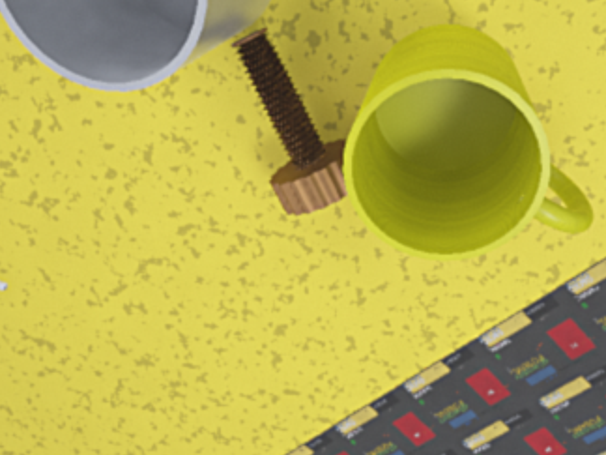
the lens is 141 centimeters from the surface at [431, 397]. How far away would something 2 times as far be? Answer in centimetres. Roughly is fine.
282 centimeters
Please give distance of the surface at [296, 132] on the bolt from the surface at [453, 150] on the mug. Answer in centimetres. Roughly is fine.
8 centimeters
